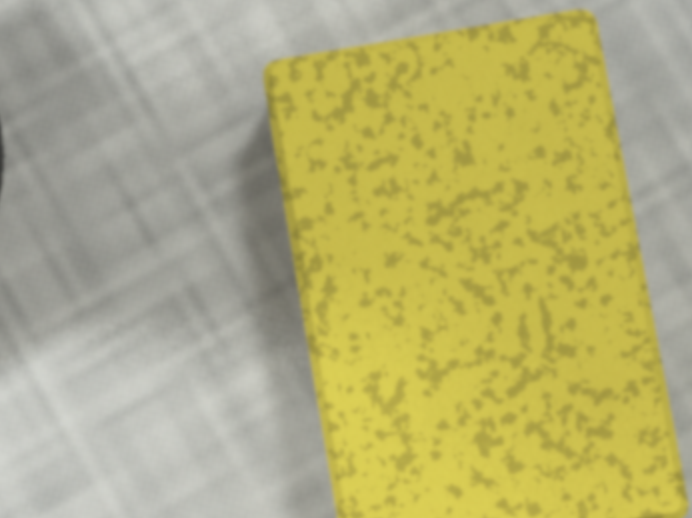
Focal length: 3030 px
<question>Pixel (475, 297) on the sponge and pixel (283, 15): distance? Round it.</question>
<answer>Approximately 9 cm.</answer>
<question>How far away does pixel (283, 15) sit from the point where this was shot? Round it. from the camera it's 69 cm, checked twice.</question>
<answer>69 cm.</answer>
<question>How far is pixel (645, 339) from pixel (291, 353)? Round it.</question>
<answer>Approximately 8 cm.</answer>
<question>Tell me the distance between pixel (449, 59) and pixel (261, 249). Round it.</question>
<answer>Approximately 6 cm.</answer>
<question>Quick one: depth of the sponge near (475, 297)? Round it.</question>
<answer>Approximately 64 cm.</answer>
